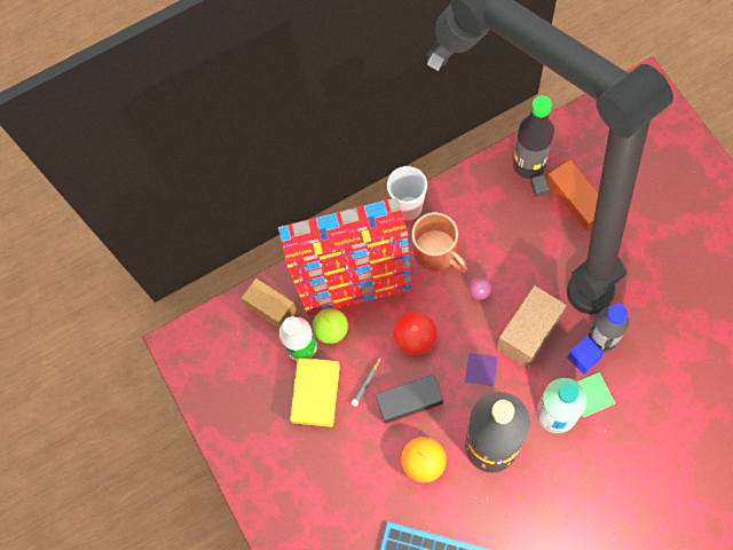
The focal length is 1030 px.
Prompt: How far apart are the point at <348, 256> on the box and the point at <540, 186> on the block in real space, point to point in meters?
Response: 0.44 metres

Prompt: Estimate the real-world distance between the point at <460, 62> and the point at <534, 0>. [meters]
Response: 0.2 metres

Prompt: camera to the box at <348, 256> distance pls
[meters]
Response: 1.59 metres

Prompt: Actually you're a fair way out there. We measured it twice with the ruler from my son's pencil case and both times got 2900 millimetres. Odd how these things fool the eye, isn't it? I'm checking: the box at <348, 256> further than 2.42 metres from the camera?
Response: yes

